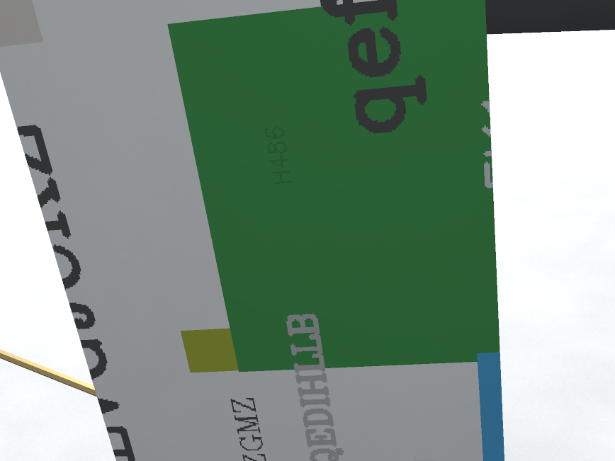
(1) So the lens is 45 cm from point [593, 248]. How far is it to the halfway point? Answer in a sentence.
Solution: That would be 22.5 cm.
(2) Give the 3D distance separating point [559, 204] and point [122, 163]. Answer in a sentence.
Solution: The straight-line distance between point [559, 204] and point [122, 163] is 35 cm.
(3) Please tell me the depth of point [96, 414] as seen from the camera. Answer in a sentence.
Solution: Relative to the camera, point [96, 414] sits at a depth of 37.6 cm.
